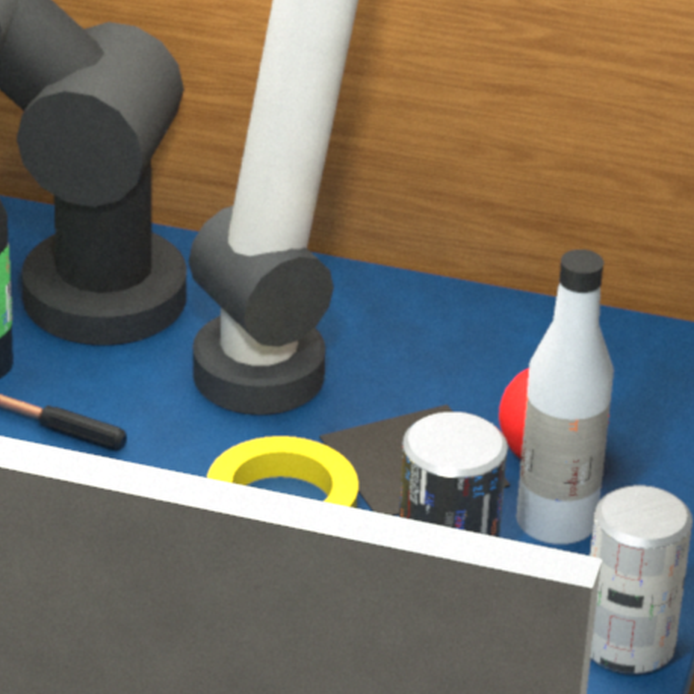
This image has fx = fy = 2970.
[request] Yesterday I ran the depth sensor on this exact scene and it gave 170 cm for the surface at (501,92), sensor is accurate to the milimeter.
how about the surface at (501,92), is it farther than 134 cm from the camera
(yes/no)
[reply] yes
